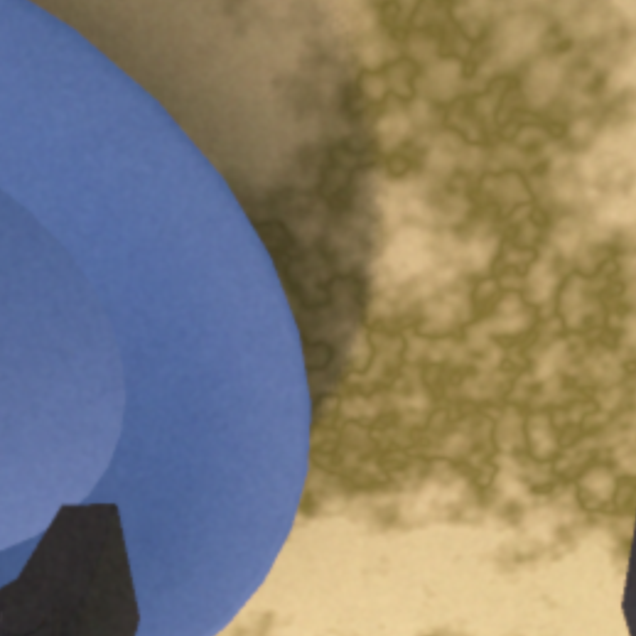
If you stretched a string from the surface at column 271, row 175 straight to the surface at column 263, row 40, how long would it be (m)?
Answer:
0.031
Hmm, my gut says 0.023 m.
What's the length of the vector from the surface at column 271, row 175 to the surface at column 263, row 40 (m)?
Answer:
0.031
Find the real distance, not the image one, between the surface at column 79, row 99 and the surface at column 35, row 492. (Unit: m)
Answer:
0.119
